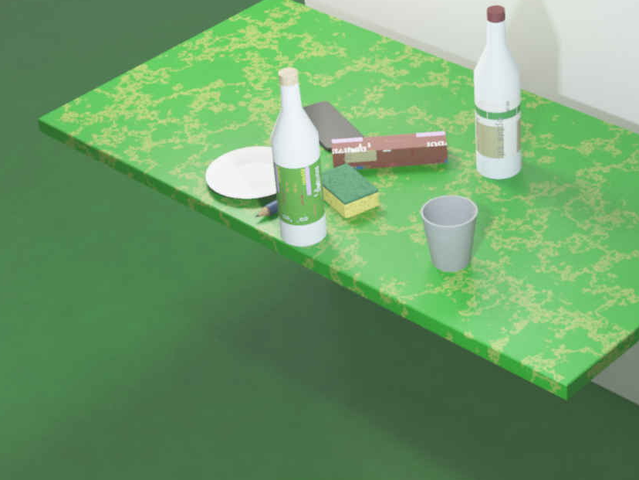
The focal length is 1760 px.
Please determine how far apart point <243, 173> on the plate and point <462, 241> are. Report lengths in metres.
0.49 metres

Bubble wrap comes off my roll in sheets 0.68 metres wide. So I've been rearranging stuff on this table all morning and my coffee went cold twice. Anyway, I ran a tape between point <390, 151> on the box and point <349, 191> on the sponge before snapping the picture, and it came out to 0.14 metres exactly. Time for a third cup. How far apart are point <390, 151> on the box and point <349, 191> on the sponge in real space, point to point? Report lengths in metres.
0.14 metres

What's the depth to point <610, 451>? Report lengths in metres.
3.45 metres

